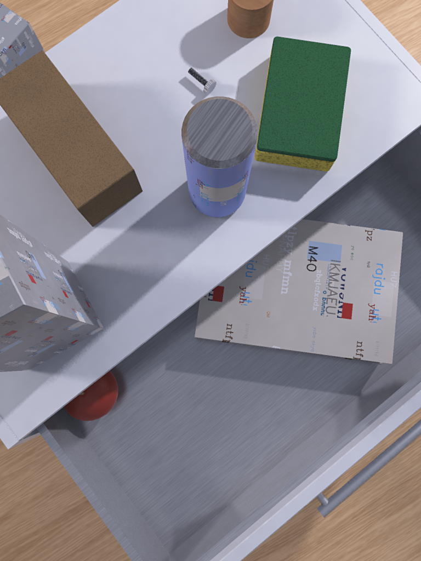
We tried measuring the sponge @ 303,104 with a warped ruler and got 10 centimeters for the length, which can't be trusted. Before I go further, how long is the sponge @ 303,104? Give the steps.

Distance from the camera ~ 48.6 cm
Edges: (294, 166), (313, 41)
Size in the image = sqrt((313 - 294)**2 + (166 - 41)**2) = 126 px
Focal length ~ 530 px
Physical size = distance from the camera * size in the image / focal length = 48.6 * 126 / 530 = 11.6 cm
